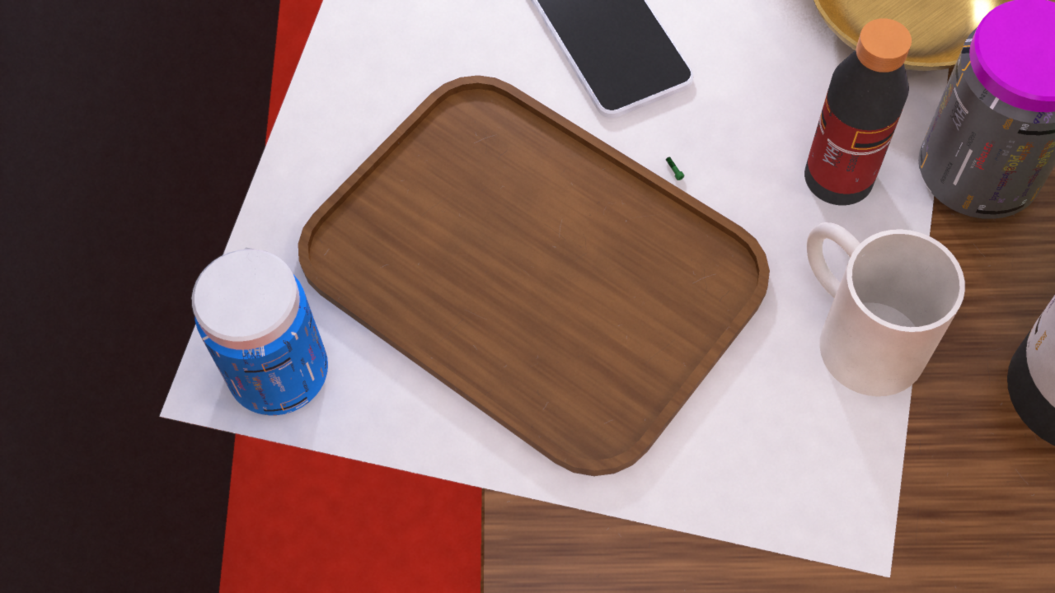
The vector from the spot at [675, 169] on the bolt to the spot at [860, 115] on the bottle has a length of 14.6 cm.
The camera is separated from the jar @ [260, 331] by 75.5 cm.
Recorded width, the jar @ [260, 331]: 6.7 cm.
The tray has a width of 30.1 cm.
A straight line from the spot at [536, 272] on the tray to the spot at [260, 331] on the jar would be 22.7 cm long.
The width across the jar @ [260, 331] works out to 6.7 cm.
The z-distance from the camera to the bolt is 99.7 cm.
